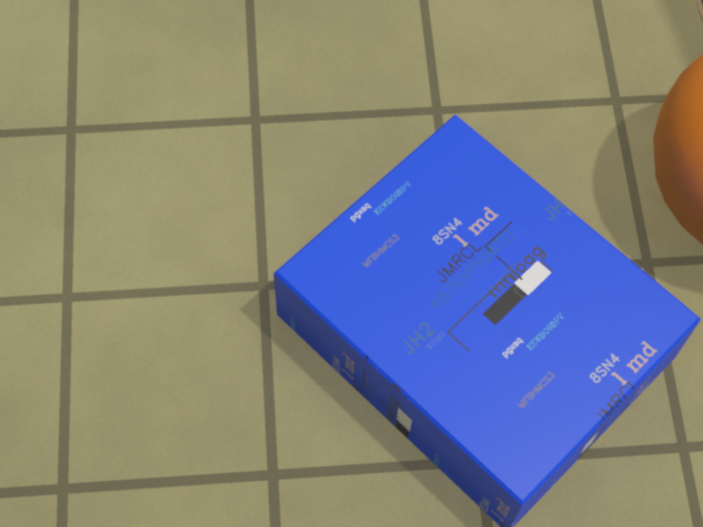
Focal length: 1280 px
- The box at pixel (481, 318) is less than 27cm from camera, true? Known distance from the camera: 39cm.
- no
